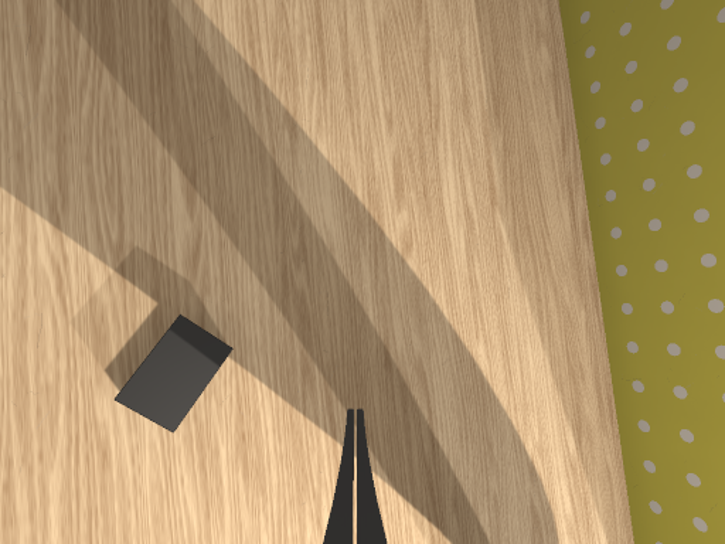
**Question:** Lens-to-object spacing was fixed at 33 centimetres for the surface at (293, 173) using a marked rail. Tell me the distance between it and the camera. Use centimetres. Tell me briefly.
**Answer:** According to the information above, 33 centimetres.

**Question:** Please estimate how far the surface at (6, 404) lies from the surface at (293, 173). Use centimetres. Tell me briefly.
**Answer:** Straight line: 23.2 centimetres.

